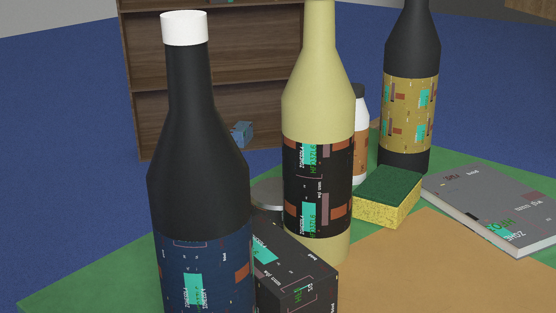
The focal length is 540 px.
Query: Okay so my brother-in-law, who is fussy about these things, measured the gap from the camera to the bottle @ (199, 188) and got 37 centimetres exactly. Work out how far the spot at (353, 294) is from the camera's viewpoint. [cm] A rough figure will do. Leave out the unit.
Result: 56
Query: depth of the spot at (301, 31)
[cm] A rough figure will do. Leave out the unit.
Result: 235
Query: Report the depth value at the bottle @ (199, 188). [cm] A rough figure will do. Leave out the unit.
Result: 37
